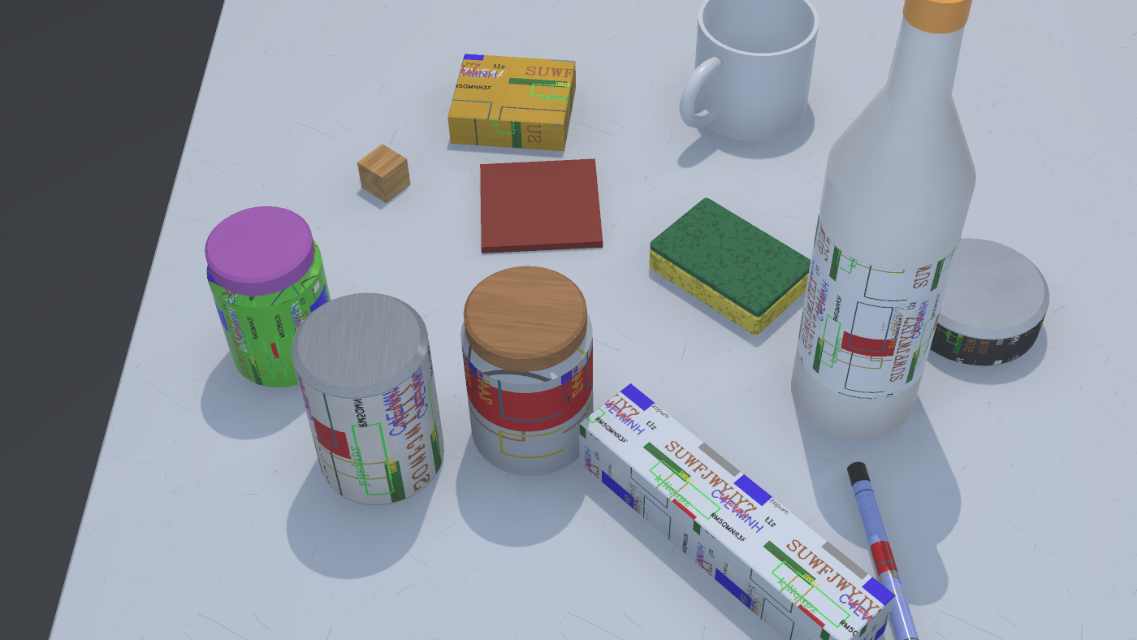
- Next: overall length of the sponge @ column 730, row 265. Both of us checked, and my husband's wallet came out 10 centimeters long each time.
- about 9.5 centimeters
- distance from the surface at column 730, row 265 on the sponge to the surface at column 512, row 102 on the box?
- about 21.7 centimeters
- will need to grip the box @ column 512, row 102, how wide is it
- about 8.7 centimeters
